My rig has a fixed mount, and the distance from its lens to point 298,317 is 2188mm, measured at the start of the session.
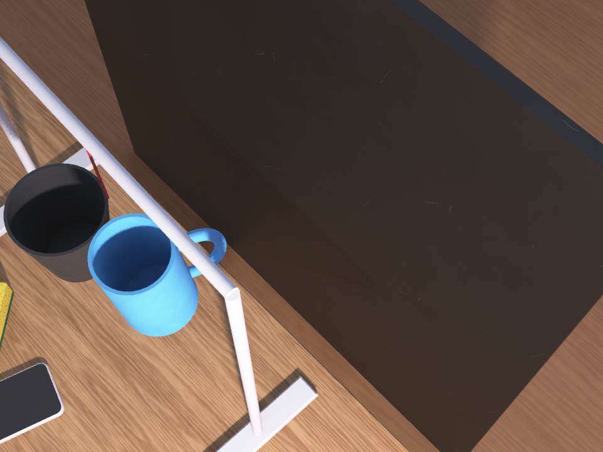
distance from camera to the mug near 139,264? 853mm
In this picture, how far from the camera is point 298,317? 2188mm
